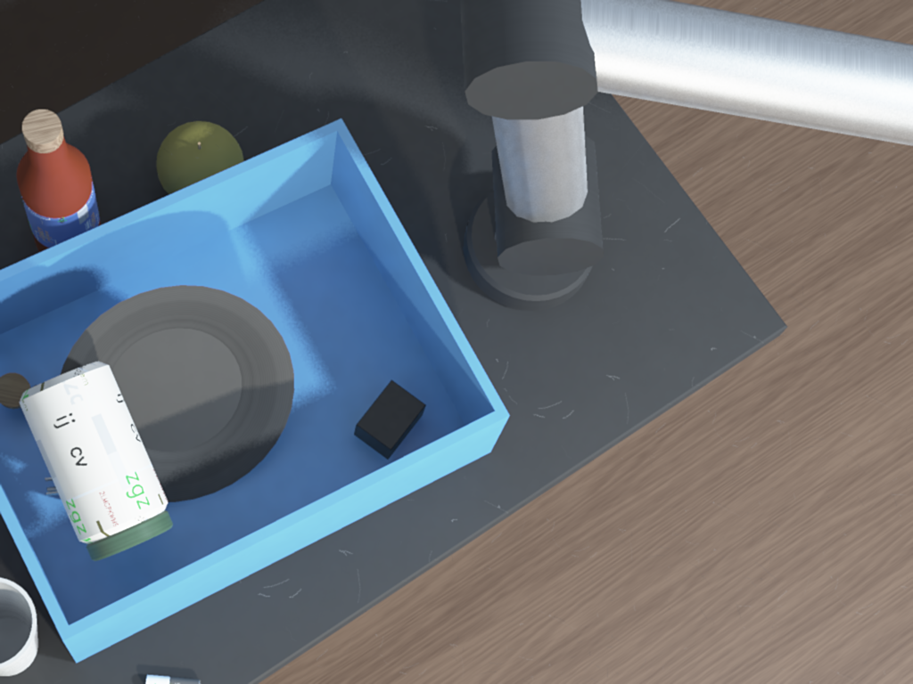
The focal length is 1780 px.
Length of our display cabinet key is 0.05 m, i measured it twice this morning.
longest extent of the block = 0.06 m
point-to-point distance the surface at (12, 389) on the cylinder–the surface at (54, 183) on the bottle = 0.19 m
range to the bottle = 1.45 m
